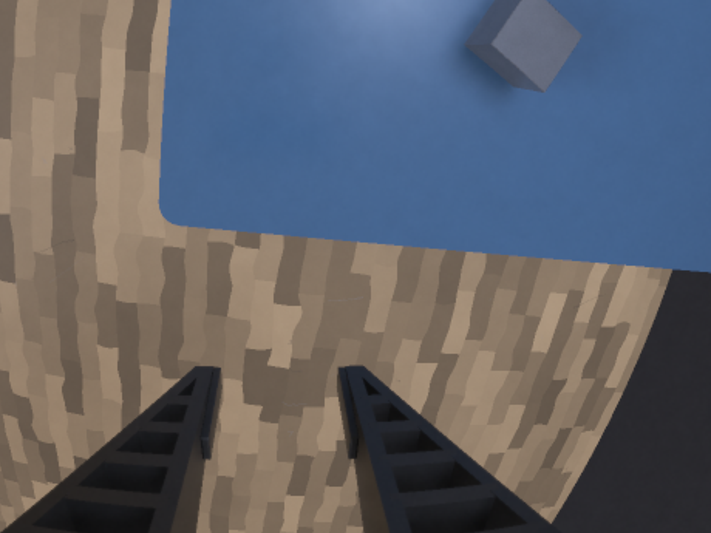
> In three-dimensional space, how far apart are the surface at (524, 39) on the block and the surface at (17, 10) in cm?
26.1 cm.
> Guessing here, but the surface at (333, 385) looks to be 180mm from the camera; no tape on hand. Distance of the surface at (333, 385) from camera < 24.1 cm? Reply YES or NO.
NO.
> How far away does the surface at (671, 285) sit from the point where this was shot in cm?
152.2 cm.
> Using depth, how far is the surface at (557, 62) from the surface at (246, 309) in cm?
21.6 cm.
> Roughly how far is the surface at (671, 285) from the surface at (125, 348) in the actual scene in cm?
170.5 cm.
